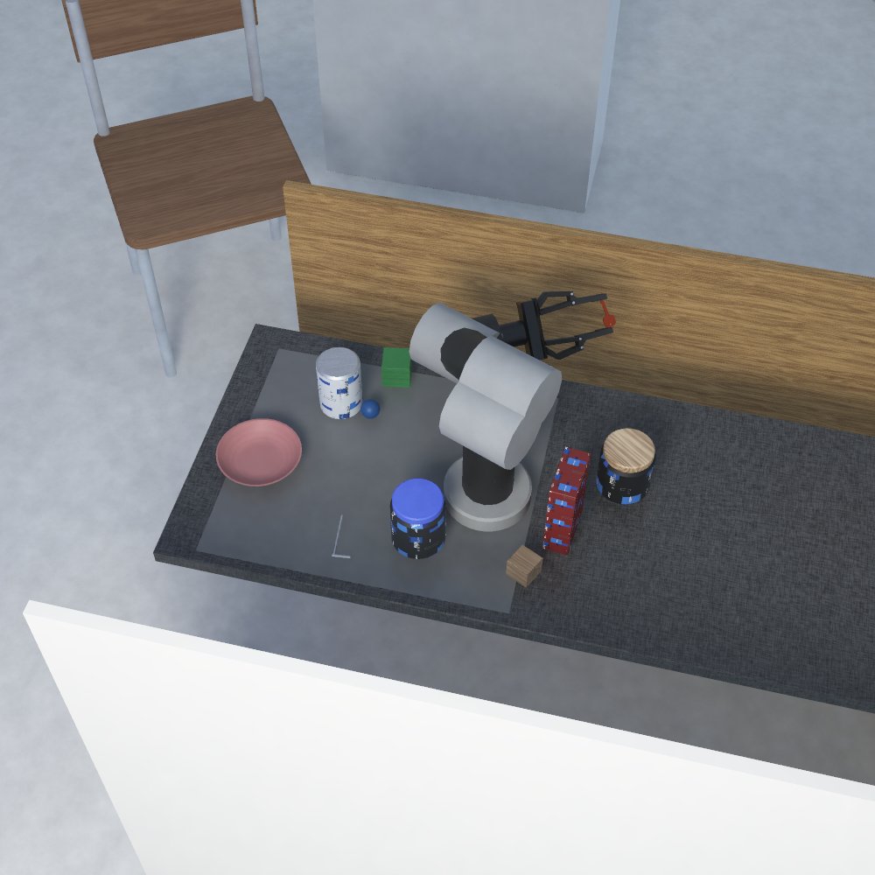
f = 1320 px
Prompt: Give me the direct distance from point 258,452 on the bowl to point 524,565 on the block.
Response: Estimated: 0.5 m.

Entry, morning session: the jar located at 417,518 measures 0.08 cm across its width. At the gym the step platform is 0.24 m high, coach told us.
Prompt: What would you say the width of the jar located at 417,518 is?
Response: I think there's been a mix-up: it looks like 0.08 m, not 0.08 cm.

